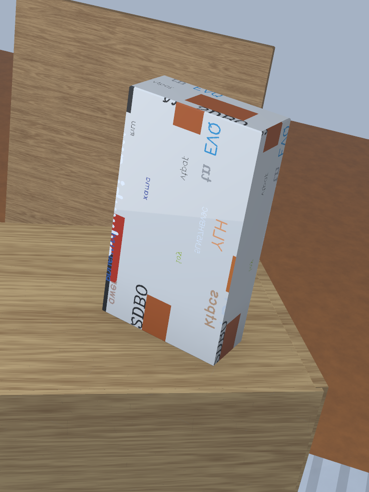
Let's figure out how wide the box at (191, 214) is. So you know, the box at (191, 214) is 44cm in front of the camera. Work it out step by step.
Depth = 44.0 cm (given)
Opposite edges: (115, 203), (264, 237)
Size in pixels = sqrt((264 - 115)**2 + (237 - 203)**2) = 153 px
Focal length ~ 810 px
Actual size = depth * size in pixels / focal length = 44.0 * 153 / 810 = 8.3 cm
